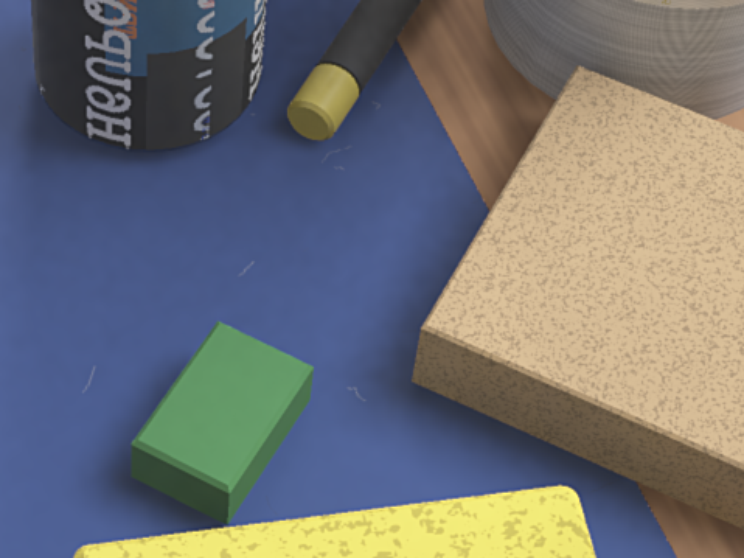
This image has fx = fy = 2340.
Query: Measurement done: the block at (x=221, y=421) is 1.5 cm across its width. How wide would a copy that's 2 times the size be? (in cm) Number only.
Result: 3
